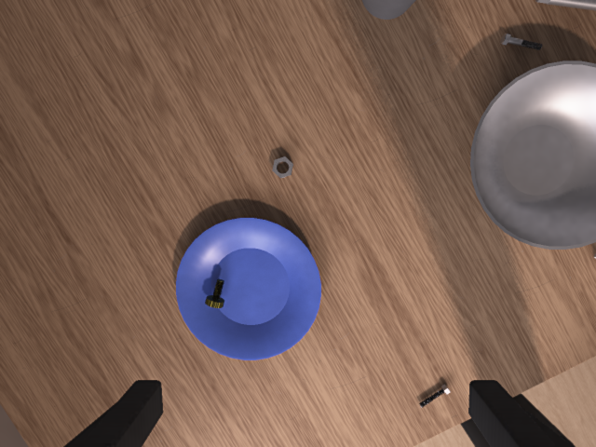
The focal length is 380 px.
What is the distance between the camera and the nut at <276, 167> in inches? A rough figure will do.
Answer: 15
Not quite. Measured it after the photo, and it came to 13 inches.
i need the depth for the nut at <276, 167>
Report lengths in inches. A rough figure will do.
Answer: 13
